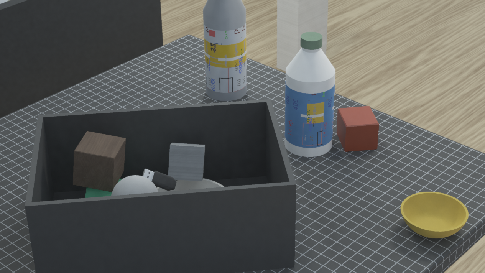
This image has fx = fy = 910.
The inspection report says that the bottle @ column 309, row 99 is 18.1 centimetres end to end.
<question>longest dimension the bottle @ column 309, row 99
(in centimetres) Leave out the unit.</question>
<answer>18.1</answer>
